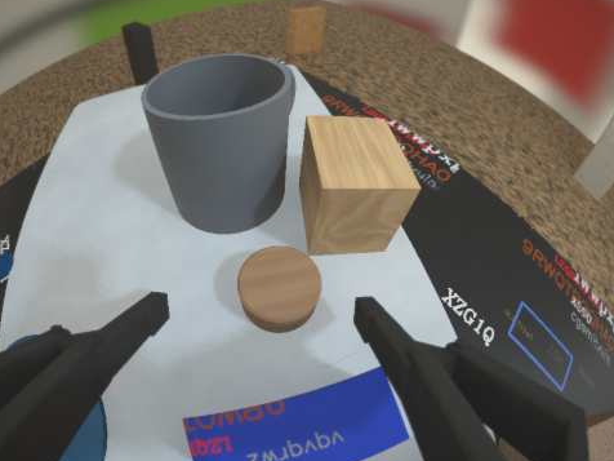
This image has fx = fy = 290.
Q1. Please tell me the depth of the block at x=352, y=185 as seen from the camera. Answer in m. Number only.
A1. 0.123

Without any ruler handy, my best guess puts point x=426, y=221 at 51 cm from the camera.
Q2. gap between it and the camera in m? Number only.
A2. 0.192

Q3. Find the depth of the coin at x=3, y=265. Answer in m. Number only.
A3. 0.125

